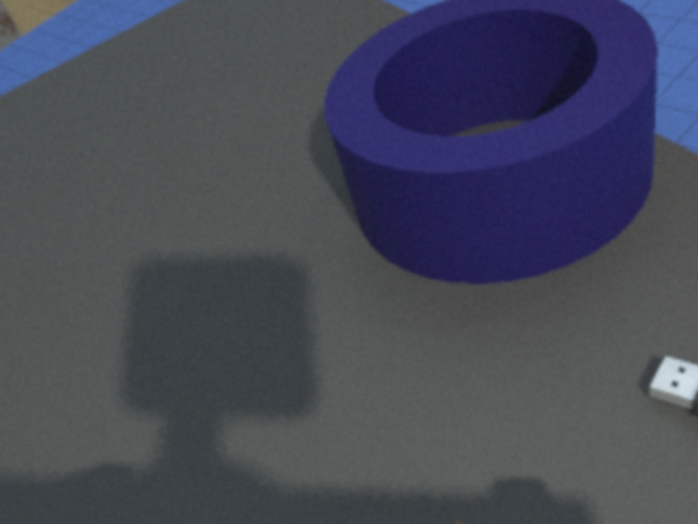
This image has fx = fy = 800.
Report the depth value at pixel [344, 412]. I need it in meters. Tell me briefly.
It's about 0.25 metres away.
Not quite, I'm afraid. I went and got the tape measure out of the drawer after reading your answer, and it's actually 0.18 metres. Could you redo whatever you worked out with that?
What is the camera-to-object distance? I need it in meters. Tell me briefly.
The depth is 0.18 metres.
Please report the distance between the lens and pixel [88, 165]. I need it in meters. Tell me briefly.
The camera is 0.29 metres from pixel [88, 165].
